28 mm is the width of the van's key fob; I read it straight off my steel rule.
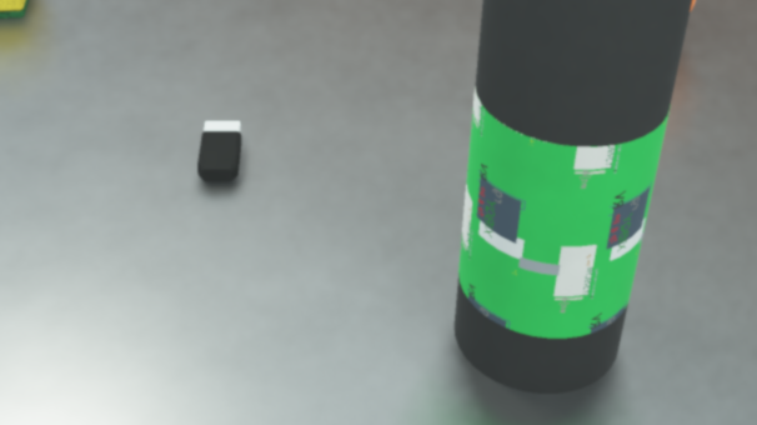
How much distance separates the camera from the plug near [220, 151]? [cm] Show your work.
True size ~ 2.5 cm
Edge pixels: (200, 151), (240, 151)
Size in the image = 240 - 200 = 40 px
Focal length ~ 1140 px
Depth = focal length * true size / size in the image = 1140 * 2.5 / 40 = 71.2 cm
